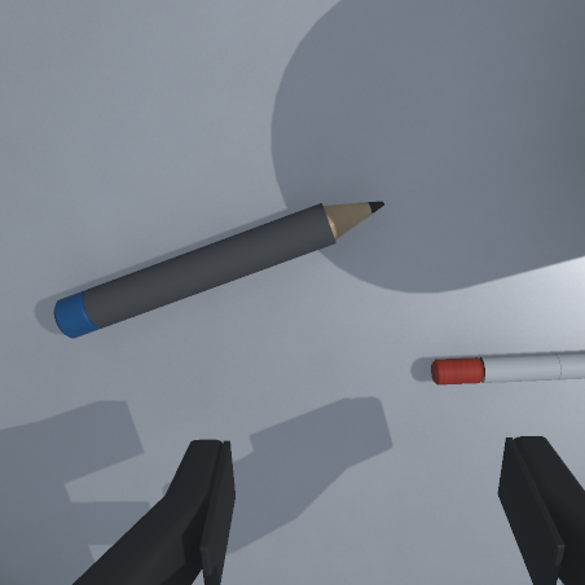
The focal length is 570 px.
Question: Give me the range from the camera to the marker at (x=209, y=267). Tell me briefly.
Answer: 5.8 inches.

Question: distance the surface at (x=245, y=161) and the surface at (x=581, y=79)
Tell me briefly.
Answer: I'd say 3.6 inches.

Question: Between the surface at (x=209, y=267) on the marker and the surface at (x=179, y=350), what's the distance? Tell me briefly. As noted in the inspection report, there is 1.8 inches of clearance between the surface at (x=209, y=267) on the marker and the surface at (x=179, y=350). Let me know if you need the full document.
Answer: It's 1.8 inches, as stated.

